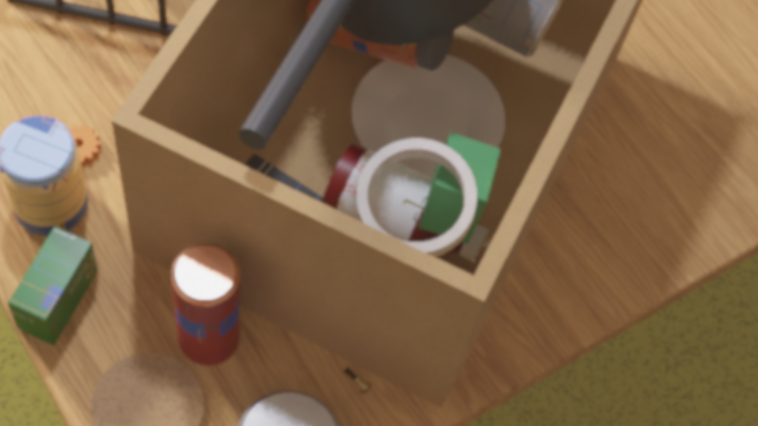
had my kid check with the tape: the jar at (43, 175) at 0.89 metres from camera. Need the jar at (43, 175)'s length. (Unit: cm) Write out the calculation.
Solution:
Depth ≈ 89.0 cm (your figure)
Edge pixels: (28, 117), (54, 225)
Apparent size = √((54 − 28)² + (225 − 117)²) = 111 px
Focal length ≈ 1320 px
Actual size = depth × apparent size / focal length = 89.0 × 111 / 1320 = 7.5 cm
